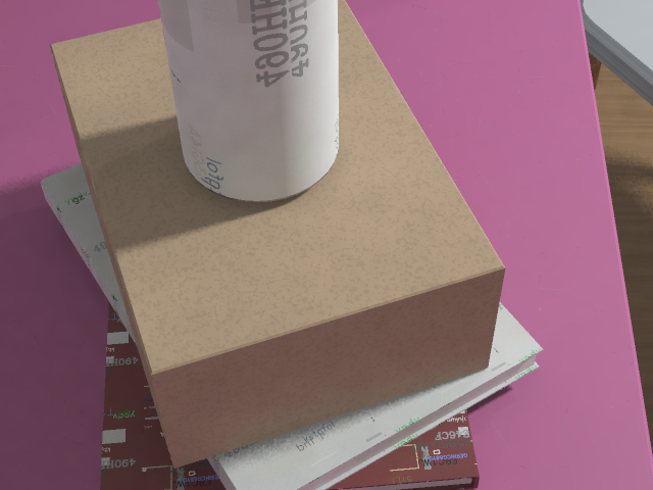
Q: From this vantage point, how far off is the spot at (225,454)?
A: about 458 mm
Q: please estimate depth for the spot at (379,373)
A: about 454 mm
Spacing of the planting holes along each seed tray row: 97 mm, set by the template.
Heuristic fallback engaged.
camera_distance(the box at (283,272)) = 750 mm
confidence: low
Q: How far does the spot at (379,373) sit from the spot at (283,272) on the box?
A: about 63 mm
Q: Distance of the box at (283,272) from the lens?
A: about 428 mm
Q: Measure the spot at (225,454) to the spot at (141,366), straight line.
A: about 70 mm
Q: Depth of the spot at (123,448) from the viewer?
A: about 477 mm
